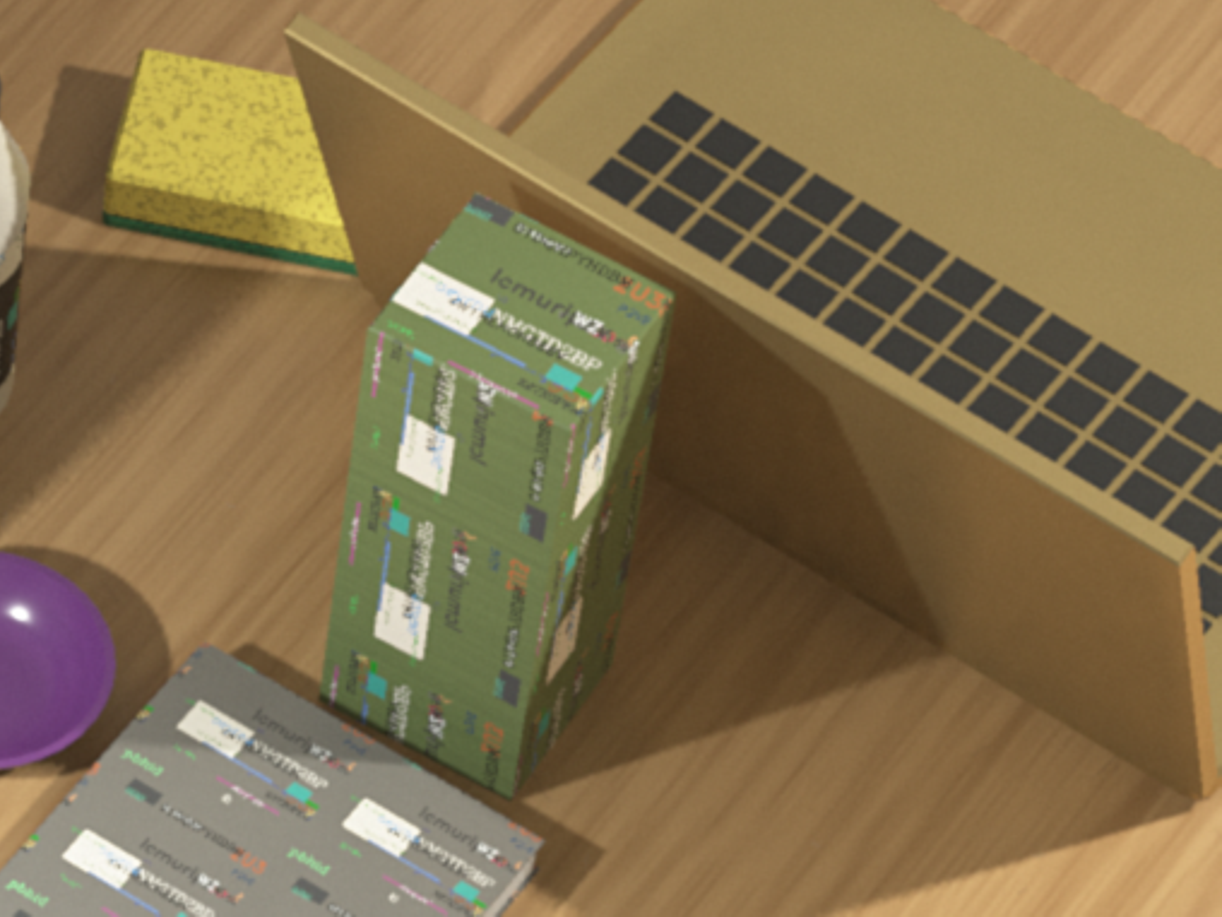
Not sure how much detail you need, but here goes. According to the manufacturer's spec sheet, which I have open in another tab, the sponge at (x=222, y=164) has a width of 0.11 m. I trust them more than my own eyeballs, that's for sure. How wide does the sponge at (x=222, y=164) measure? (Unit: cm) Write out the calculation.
True size ≈ 11.0 cm (your figure)
Answer: 11.0 cm
